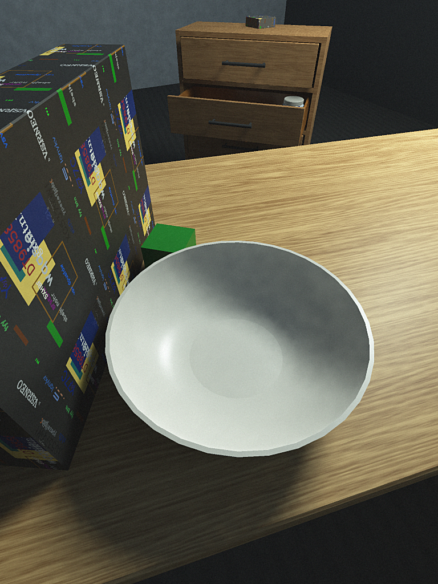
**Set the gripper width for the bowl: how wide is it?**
0.188 m

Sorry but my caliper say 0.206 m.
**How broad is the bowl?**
0.206 m

